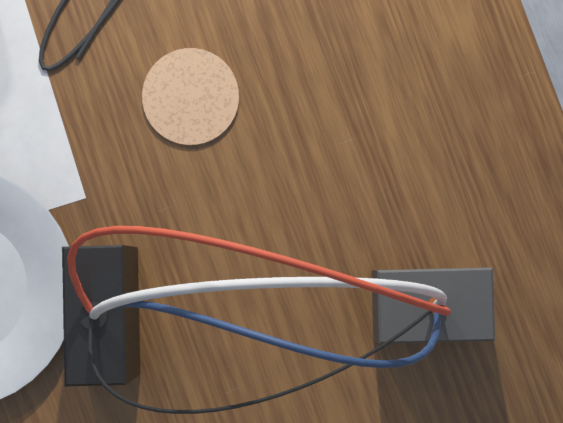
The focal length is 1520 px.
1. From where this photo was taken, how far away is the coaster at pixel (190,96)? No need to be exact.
1.5 metres
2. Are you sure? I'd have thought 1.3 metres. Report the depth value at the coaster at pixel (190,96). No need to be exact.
1.5 metres
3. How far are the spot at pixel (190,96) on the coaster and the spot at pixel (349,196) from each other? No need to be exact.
0.2 metres
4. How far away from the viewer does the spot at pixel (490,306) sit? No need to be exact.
1.4 metres
